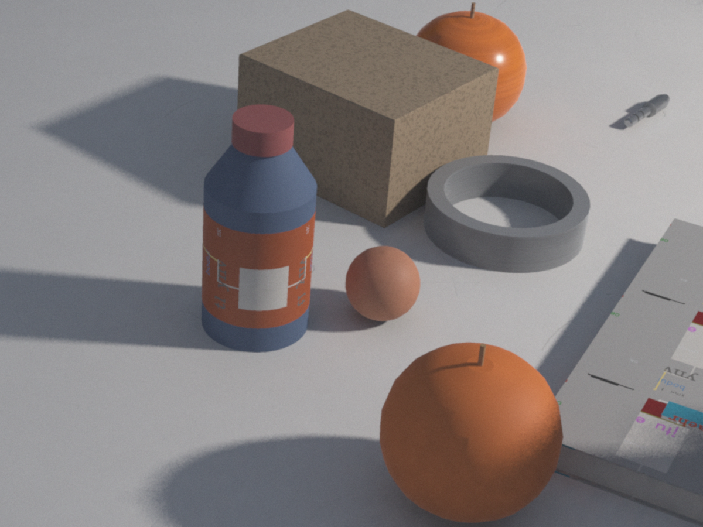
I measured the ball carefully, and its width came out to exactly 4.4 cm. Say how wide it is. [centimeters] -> 4.4 cm
